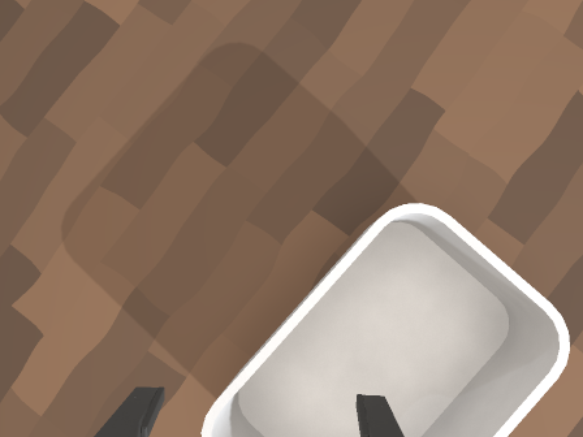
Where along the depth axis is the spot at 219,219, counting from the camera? 371 mm
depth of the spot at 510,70 363 mm
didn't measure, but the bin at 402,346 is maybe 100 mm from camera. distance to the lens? 354 mm
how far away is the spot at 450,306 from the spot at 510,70 160 mm
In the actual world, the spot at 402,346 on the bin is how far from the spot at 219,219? 145 mm
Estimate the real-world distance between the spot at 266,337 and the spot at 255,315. 16 mm
